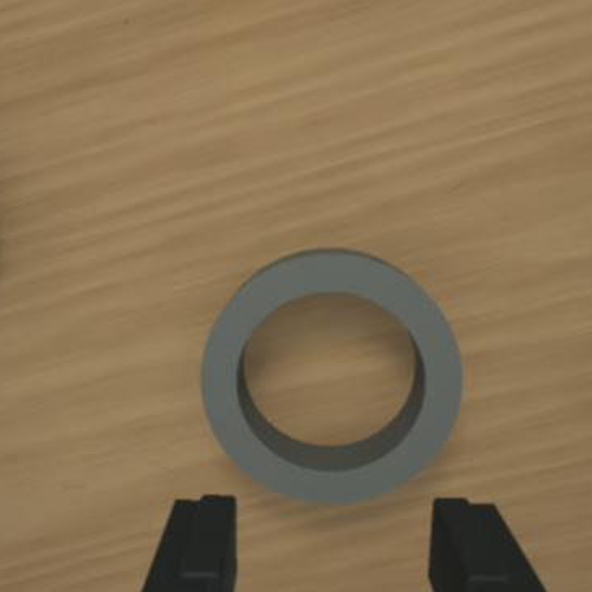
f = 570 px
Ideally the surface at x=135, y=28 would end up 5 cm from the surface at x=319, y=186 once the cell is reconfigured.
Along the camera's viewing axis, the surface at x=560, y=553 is 26 cm out.
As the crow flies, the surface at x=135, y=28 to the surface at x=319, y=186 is 10 cm.
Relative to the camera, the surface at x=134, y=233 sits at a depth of 24 cm.
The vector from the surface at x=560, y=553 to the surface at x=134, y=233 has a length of 24 cm.
